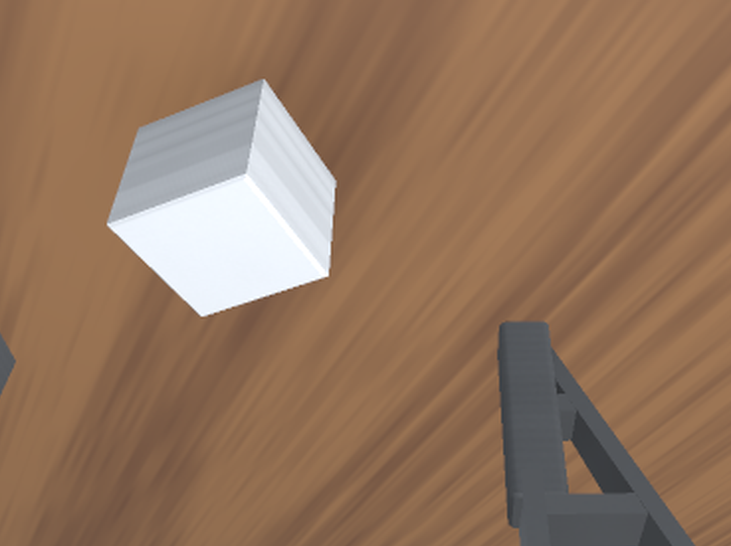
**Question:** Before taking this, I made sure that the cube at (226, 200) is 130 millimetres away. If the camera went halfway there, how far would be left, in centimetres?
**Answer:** 6.5

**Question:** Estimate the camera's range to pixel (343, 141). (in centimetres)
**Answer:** 15.3

